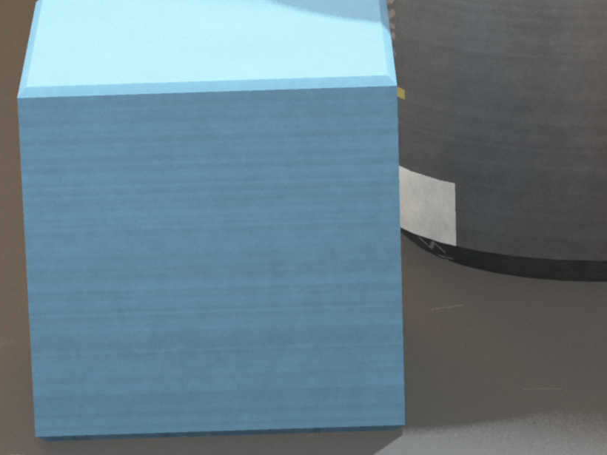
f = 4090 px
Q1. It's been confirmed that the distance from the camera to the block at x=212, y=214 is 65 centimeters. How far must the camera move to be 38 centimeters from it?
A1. 27 centimeters

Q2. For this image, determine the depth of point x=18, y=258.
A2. Approx. 75.4 centimeters

